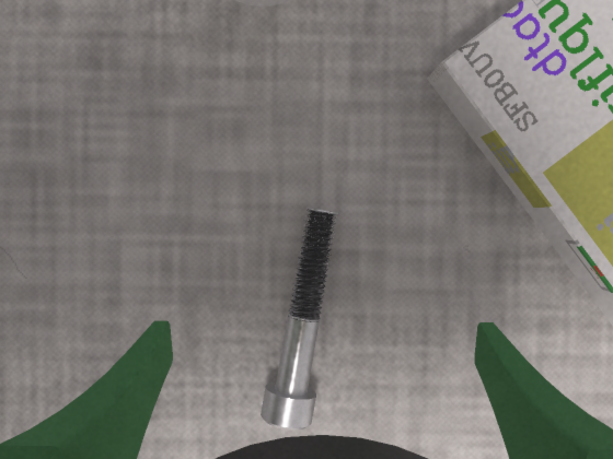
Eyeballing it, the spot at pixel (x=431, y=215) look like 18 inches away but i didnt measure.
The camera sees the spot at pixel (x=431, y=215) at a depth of 8.8 inches.
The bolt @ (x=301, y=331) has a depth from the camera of 8.3 inches.
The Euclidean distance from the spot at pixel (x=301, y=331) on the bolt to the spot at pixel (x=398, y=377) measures 1.7 inches.
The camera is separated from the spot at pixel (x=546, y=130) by 7.7 inches.
